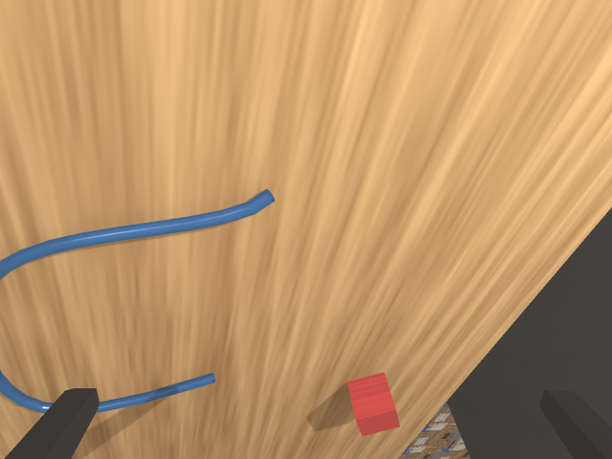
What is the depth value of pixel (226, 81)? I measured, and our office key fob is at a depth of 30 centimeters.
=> 14 centimeters
